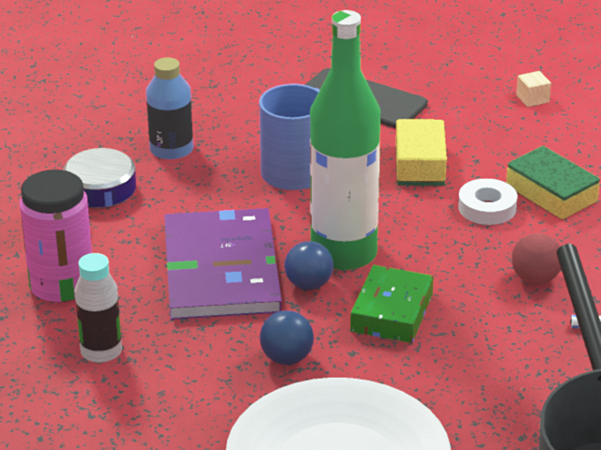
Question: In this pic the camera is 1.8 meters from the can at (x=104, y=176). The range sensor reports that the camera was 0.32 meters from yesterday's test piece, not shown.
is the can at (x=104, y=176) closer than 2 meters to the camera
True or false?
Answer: True

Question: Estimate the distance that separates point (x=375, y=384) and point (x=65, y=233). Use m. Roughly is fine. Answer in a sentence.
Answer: It comes to 0.3 meters.

